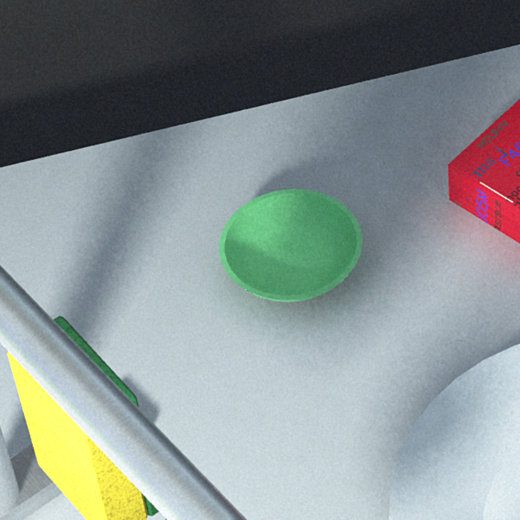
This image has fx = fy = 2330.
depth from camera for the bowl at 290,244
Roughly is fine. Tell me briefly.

I'd estimate 1.3 metres.

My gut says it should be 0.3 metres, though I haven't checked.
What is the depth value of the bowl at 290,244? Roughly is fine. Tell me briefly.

1.3 metres.

